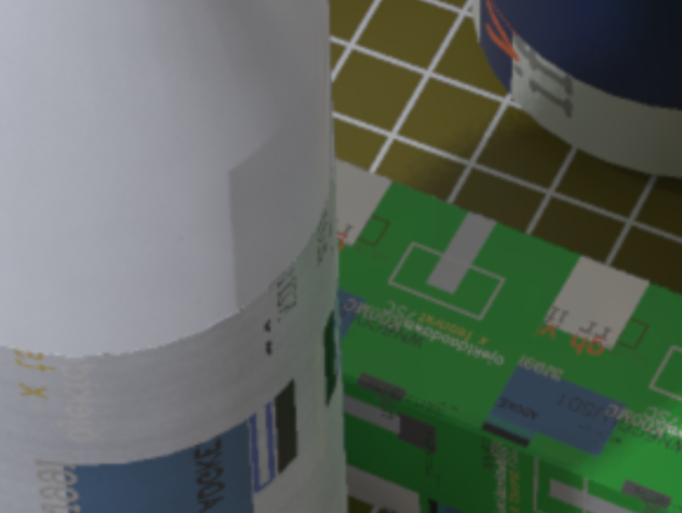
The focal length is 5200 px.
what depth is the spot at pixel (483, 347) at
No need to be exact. about 36 inches
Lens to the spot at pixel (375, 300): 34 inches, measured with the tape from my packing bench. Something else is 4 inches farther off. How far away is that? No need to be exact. 38 inches
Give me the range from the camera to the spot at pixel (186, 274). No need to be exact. about 28 inches
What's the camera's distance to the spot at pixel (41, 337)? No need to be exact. about 29 inches
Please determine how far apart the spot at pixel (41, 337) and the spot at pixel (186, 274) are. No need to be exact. about 1 inch
